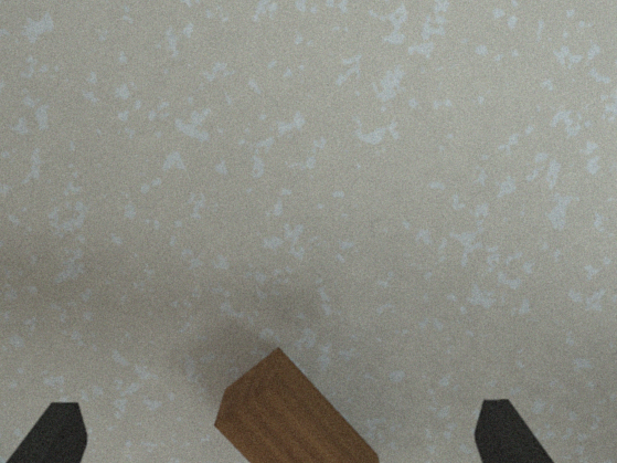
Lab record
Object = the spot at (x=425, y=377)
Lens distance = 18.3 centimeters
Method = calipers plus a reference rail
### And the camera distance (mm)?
183 millimeters

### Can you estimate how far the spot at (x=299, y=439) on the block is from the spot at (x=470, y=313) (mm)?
74 millimeters

